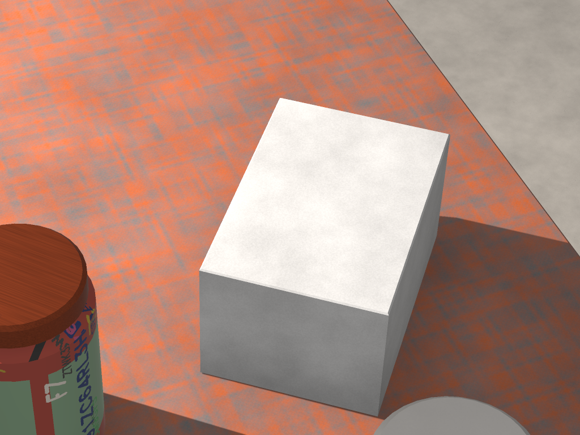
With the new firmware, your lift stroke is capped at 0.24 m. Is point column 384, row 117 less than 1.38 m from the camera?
yep
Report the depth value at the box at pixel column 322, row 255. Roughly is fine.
I'd estimate 0.8 m.
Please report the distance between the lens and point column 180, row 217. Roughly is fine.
It's 0.92 m away.
